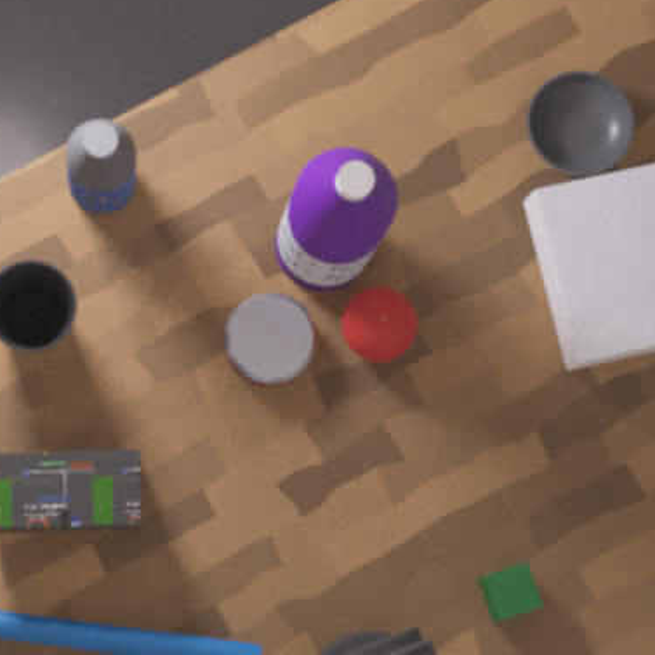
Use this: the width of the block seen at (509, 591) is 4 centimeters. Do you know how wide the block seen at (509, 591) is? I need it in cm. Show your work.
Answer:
Physical span = 4.0 cm (given)
Answer: 4.0 cm
